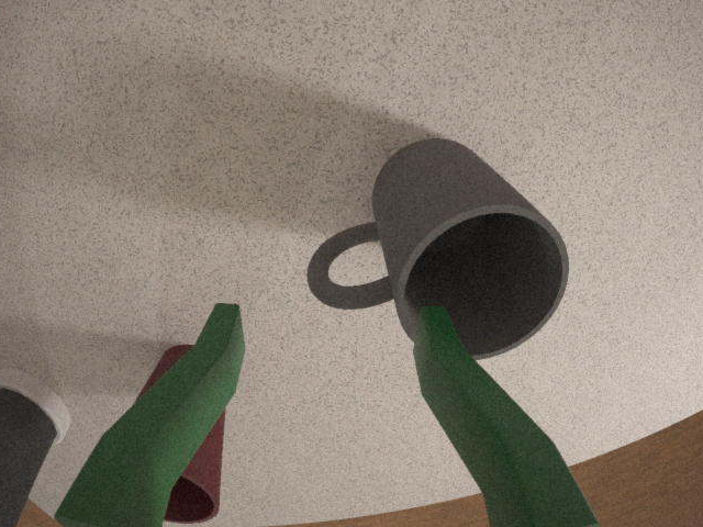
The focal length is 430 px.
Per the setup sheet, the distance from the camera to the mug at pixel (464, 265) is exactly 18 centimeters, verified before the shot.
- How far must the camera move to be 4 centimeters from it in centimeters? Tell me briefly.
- Going by the figure you gave, it's 14 centimeters.
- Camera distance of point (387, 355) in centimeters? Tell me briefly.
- It's 23 centimeters away.
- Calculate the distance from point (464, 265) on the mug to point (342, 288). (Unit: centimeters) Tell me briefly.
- I get 6.8 centimeters.
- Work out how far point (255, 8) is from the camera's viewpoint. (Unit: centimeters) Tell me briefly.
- The camera is 14.1 centimeters from point (255, 8).
